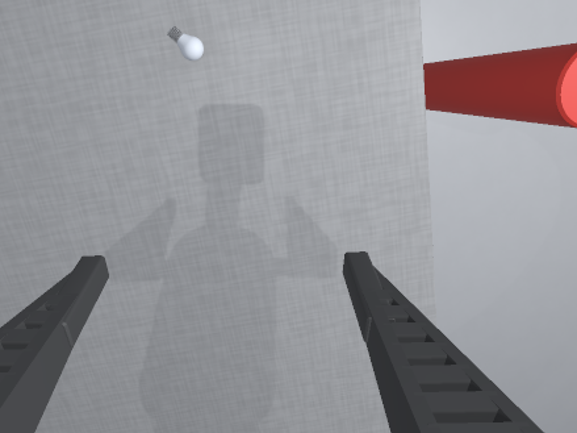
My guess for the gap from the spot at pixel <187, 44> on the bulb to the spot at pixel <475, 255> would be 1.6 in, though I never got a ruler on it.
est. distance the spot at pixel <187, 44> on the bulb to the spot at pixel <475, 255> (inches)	53.2
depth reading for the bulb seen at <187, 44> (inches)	14.1
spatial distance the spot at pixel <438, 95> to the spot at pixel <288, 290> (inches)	16.9
